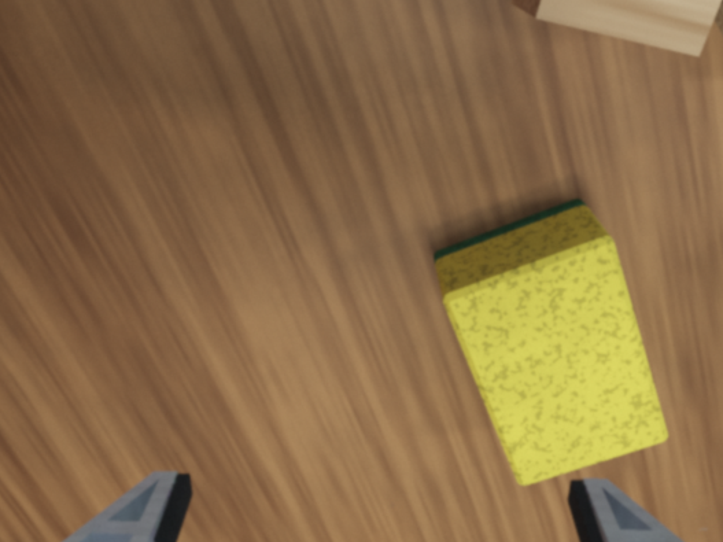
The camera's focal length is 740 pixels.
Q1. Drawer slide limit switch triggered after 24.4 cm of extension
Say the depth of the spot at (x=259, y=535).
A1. roughly 33.4 cm

